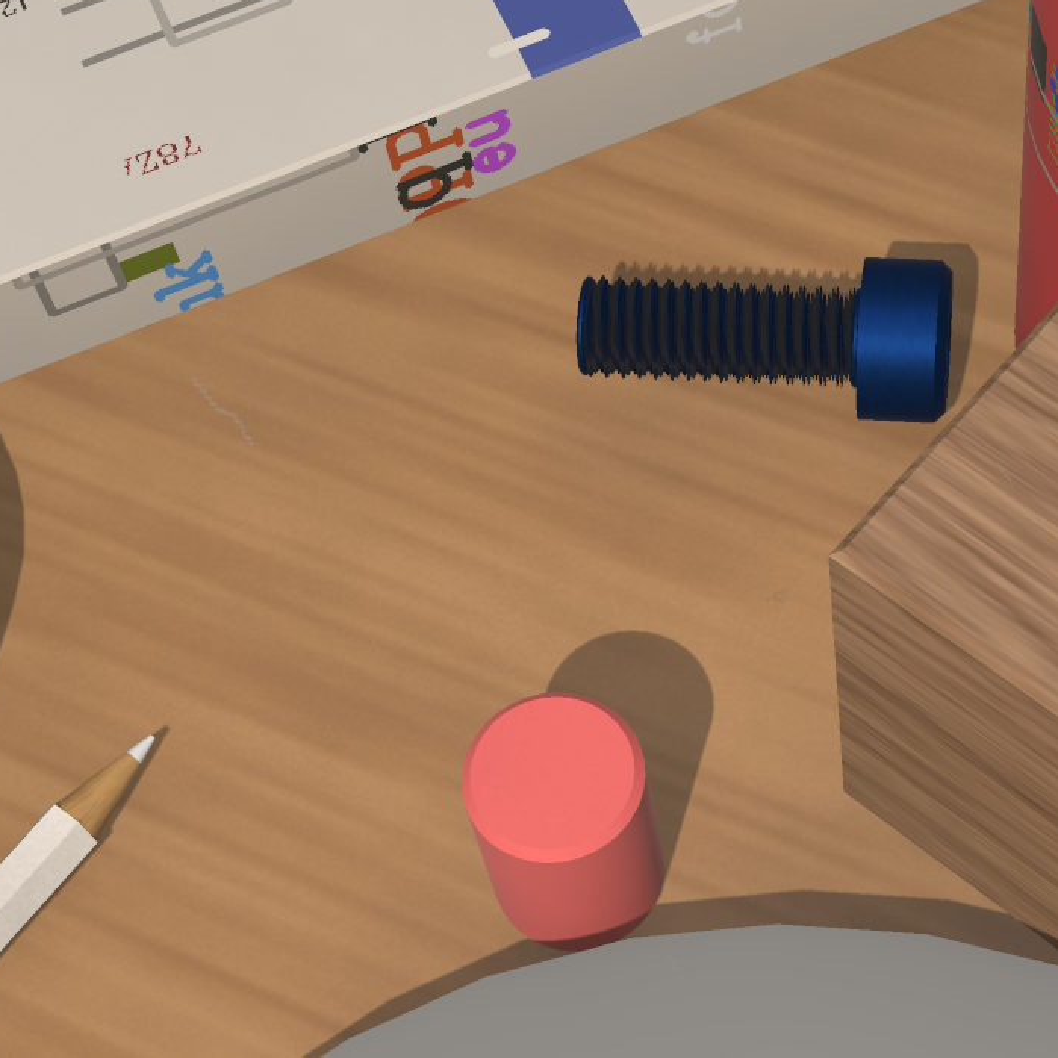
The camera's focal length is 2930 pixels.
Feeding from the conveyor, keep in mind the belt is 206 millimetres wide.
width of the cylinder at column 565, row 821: 24 millimetres
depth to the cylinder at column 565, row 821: 386 millimetres
